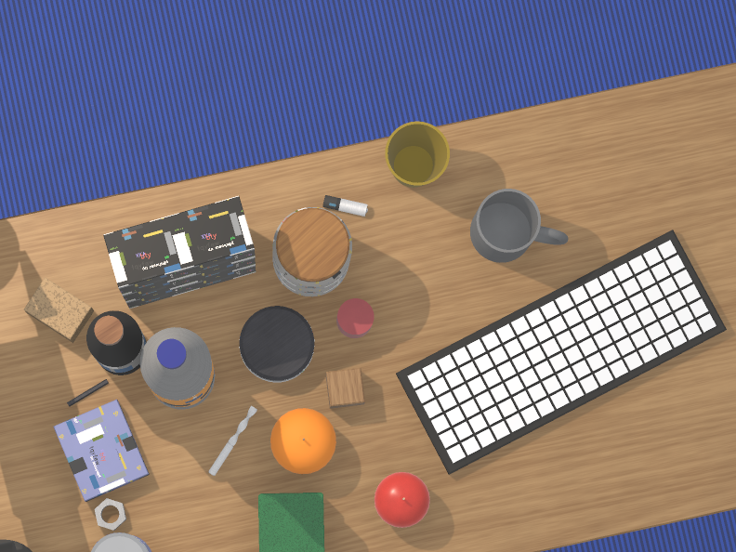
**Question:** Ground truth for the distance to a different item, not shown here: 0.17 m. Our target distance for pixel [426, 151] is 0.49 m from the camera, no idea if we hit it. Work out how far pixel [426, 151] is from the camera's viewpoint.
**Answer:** ~2.97 m

